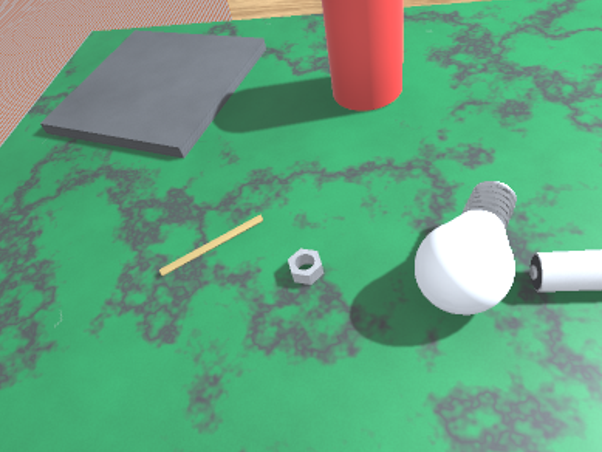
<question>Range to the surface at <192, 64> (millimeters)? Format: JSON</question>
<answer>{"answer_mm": 319}</answer>
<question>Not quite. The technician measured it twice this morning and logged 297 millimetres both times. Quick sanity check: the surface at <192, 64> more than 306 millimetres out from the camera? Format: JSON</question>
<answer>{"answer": false}</answer>
